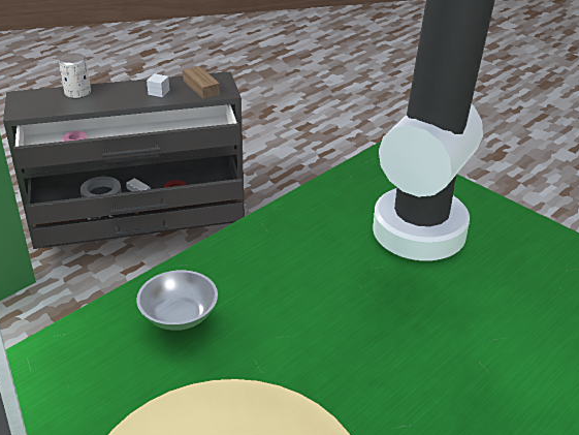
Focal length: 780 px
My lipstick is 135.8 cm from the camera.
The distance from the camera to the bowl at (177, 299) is 83.7 cm.
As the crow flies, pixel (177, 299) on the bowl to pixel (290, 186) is 184.7 cm.
